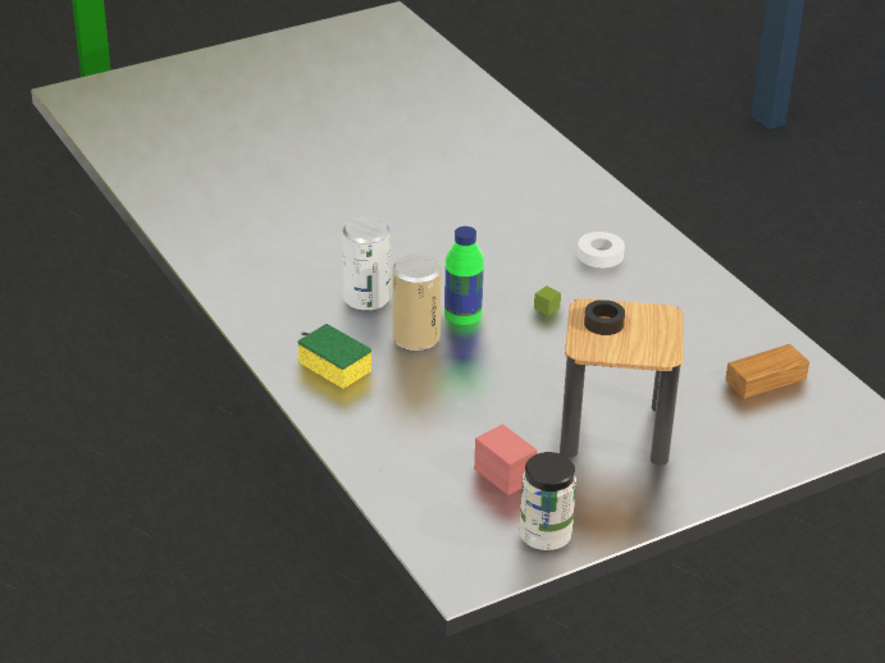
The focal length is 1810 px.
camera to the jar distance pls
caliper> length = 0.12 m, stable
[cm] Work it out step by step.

Physical size = 12.0 cm (given)
Opposite edges: (545, 549), (550, 452)
Size in pixels = √((550 − 545)² + (549 − 452)²) = 97 px
Distance = focal length × physical size / size in pixels = 1810 × 12.0 / 97 = 223.9 cm
